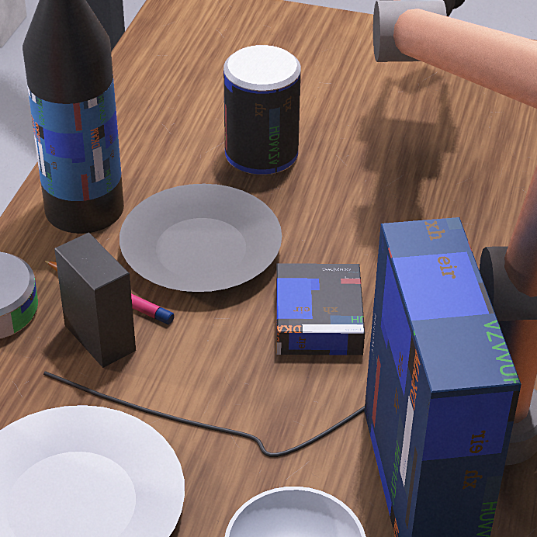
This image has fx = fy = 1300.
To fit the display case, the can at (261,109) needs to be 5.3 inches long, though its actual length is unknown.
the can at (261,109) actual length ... 5 inches
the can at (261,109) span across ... 2.8 inches
